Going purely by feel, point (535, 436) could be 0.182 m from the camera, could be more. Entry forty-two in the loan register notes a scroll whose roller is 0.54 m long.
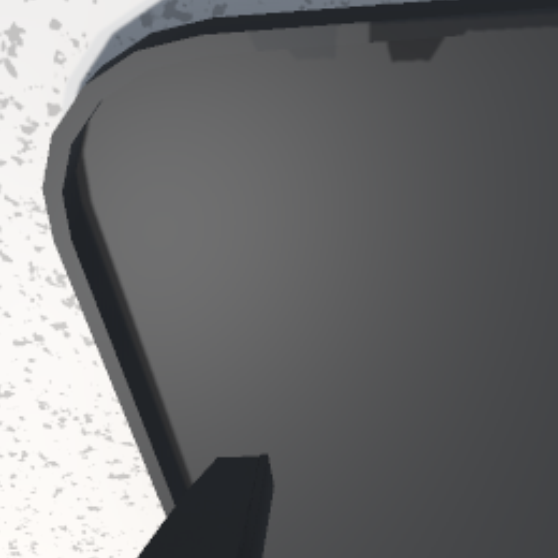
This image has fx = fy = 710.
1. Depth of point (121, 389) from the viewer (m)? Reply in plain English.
0.211 m.
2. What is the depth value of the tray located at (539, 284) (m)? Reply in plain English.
The camera is 0.187 m from the tray located at (539, 284).
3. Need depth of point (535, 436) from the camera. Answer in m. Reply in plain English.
Roughly 0.223 m from the viewpoint.
